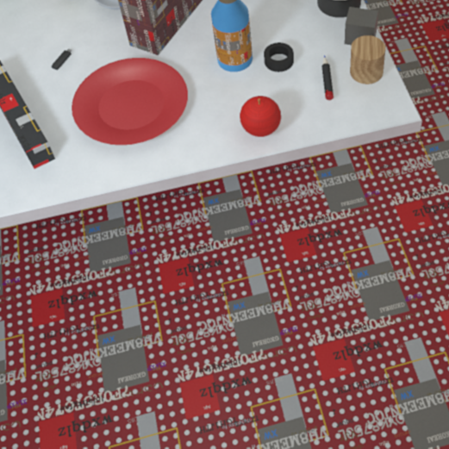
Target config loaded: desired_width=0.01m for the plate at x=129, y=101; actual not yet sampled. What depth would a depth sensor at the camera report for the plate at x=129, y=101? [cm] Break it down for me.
Actual span ≈ 17.5 cm
Edges: (72, 101), (186, 101)
Span in the image = 186 - 72 = 114 px
Focal length ≈ 790 px
Depth = focal length × actual span / span in the image = 790 × 17.5 / 114 = 121.3 cm
